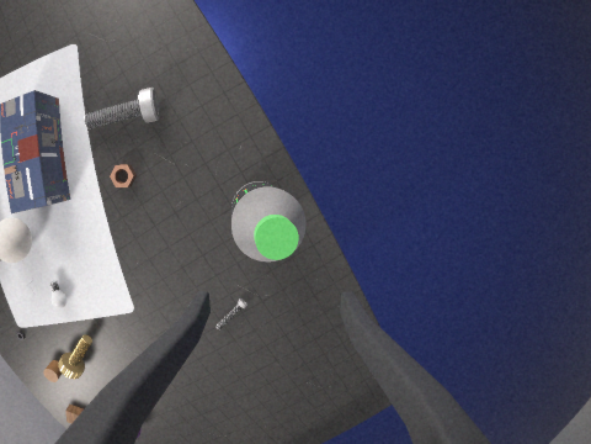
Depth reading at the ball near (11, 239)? 26.3 centimeters.
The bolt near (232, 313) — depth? 37.4 centimeters.
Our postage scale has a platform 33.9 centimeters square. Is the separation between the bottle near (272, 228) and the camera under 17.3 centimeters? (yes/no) No.
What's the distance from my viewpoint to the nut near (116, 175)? 31.8 centimeters.
